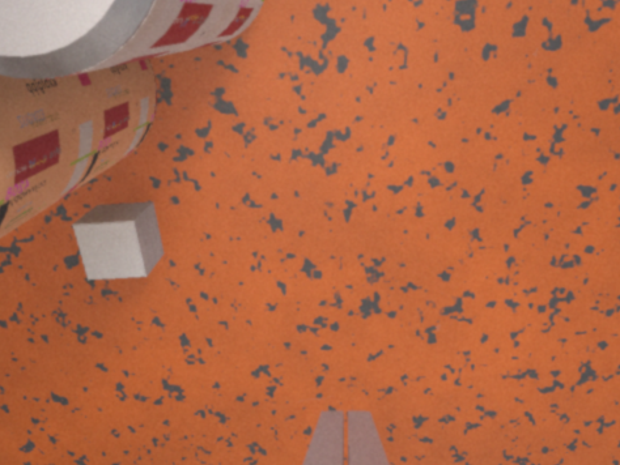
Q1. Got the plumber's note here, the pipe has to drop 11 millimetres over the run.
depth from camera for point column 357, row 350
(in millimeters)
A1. 267

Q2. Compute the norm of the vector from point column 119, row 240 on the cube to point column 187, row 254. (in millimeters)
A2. 36

